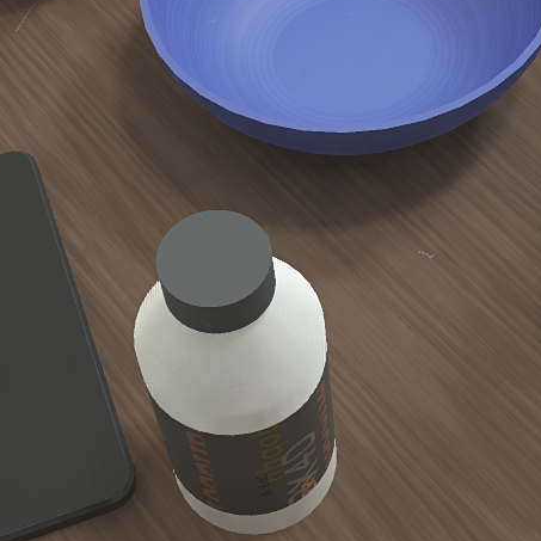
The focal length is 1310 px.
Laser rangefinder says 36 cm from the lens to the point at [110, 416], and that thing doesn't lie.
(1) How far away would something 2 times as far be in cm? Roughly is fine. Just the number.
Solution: 72
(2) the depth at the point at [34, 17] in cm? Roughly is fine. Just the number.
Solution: 46
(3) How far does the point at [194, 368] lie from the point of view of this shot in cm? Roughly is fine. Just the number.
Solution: 29
